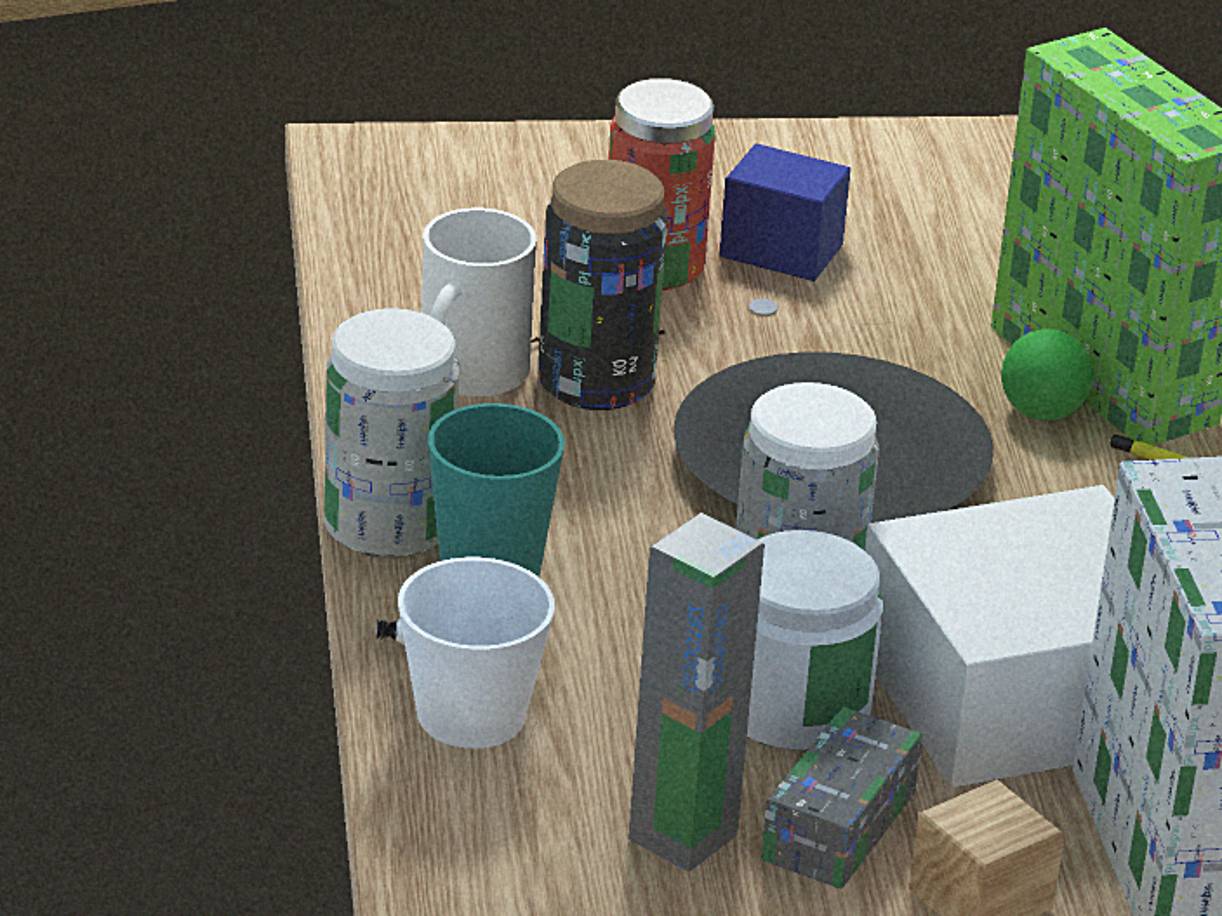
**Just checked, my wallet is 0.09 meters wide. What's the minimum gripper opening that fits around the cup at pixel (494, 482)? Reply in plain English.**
The cup at pixel (494, 482): about 0.07 meters.

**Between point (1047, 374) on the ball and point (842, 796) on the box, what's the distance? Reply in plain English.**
That's roughly 0.45 meters.

